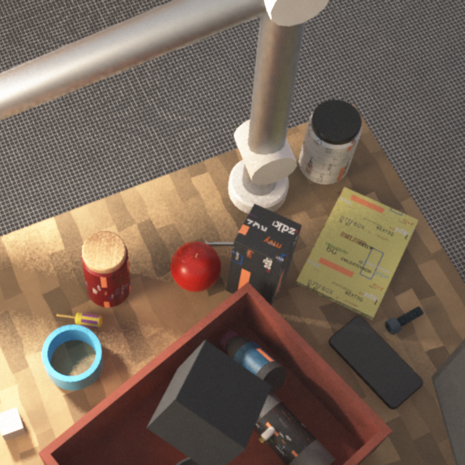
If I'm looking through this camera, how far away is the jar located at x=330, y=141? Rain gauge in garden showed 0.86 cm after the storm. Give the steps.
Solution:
True span ≈ 8.3 cm
Opposite edges: (305, 135), (355, 148)
Span in pixels = sqrt((355 - 305)^2 + (148 - 135)^2) = 52 px
Focal length ≈ 950 px
Distance = focal length * true span / span in pixels = 950 * 8.3 / 52 = 151.6 cm
